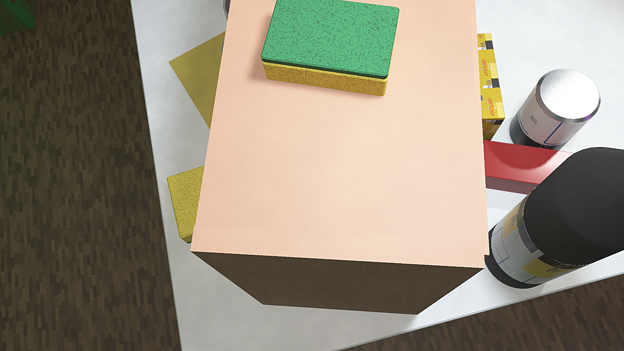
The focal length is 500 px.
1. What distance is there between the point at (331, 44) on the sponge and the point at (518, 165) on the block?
around 38.2 cm
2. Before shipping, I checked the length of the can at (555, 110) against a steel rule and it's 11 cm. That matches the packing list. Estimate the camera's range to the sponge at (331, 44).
around 36.8 cm
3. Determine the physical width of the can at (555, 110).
around 7.5 cm
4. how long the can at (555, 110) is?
11 cm
